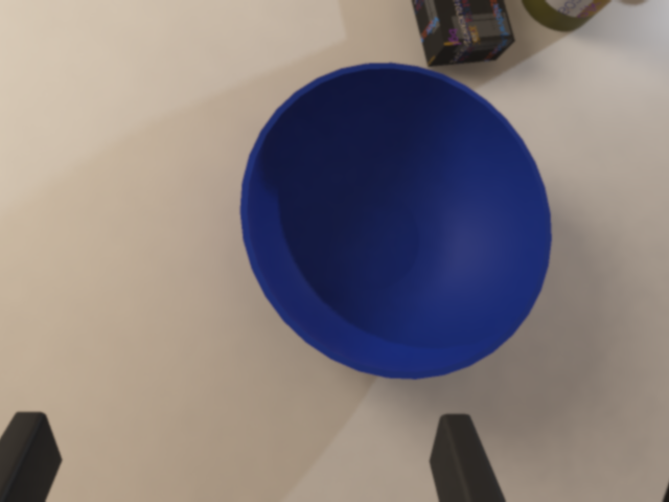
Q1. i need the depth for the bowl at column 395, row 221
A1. Around 11.5 inches.

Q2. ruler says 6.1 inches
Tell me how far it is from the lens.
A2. The answer is 6.1 inches.

